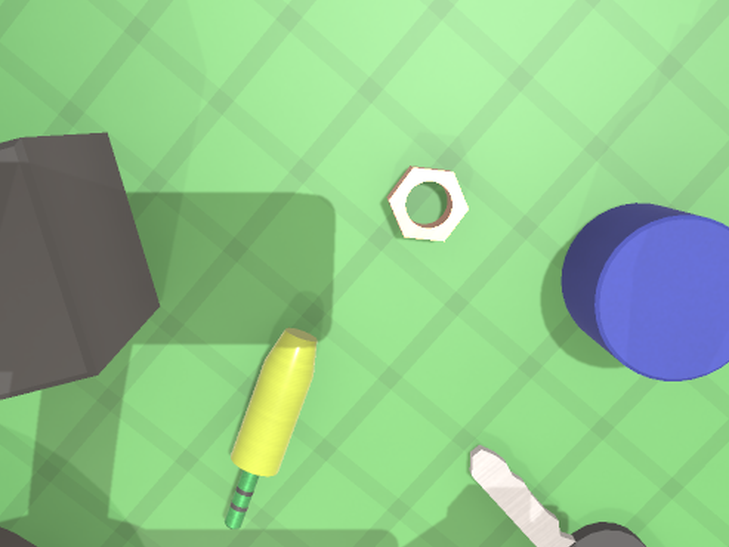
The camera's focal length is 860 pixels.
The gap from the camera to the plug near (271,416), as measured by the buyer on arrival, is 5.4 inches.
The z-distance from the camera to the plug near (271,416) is 5.4 inches.
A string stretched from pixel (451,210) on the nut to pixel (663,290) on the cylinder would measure 1.3 inches.
